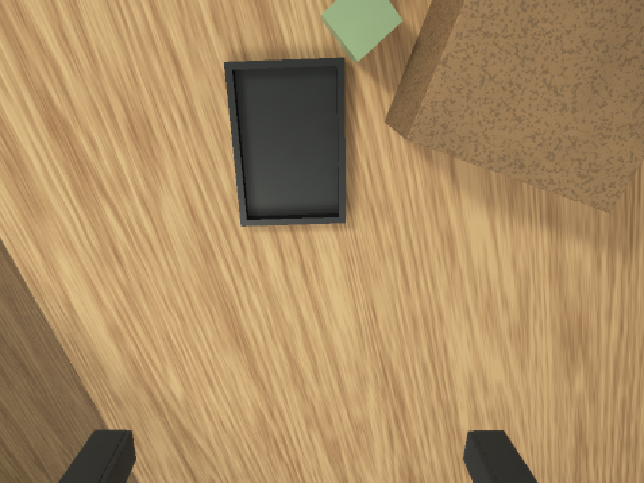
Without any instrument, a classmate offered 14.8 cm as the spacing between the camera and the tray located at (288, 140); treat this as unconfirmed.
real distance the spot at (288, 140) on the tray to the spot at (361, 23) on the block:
10.6 cm
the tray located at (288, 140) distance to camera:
35.9 cm
